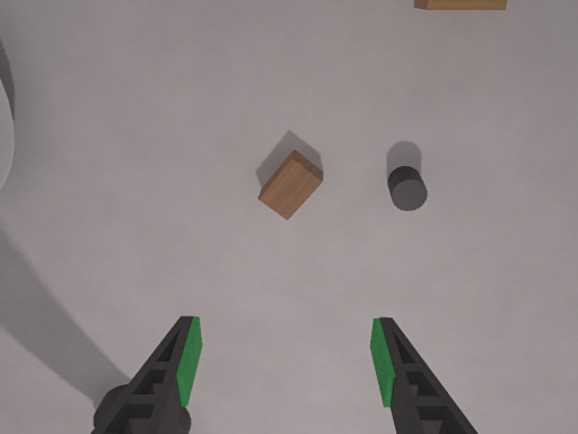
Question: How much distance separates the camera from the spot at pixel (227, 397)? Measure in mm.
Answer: 387 millimeters

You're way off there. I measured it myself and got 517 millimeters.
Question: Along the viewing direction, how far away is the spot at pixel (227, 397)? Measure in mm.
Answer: 517 millimeters

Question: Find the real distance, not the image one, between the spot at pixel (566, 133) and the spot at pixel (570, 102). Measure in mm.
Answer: 25 millimeters

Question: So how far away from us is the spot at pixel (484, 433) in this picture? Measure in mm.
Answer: 505 millimeters

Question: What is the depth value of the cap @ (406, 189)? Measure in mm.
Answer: 334 millimeters

